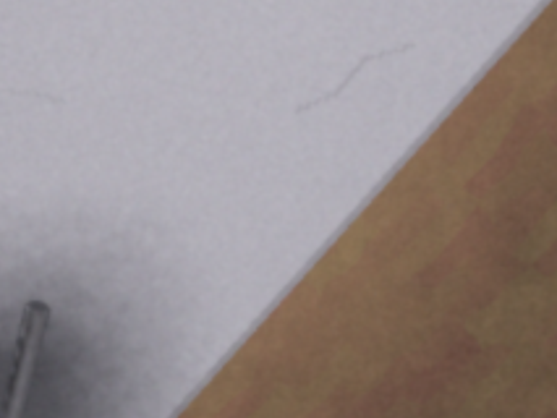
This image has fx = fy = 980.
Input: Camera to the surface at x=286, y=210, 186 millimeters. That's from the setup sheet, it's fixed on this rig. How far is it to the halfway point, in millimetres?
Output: 93 millimeters.
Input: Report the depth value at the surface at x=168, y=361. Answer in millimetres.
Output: Approximately 195 millimeters.
